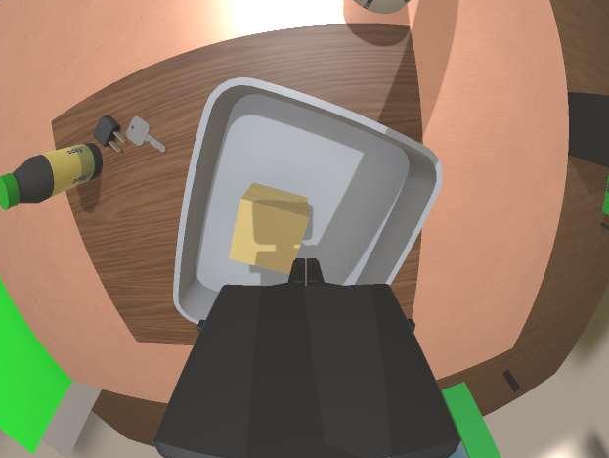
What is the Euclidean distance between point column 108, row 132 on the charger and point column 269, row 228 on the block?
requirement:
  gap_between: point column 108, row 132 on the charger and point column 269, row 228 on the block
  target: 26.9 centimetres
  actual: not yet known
20.6 centimetres
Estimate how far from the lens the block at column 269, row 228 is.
19.9 centimetres
